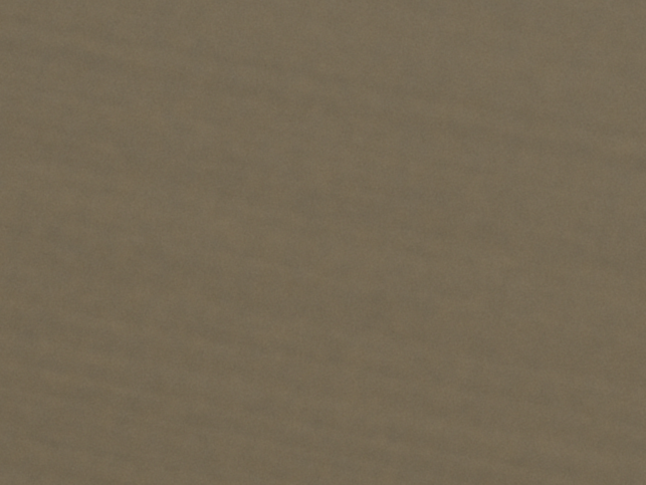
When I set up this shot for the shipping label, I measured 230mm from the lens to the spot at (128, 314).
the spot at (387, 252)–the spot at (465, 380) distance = 19mm
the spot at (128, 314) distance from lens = 230mm
